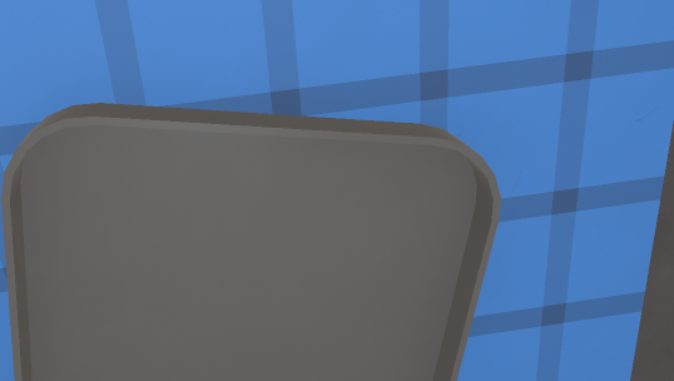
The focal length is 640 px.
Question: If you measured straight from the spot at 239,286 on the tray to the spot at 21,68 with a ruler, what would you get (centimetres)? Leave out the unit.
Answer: 11.1

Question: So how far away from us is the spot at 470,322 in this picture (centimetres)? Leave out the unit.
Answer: 25.5

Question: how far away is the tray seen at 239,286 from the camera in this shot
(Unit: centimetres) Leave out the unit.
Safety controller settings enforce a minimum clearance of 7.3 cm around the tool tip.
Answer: 24.4

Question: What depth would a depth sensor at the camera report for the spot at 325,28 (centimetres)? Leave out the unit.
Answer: 21.7

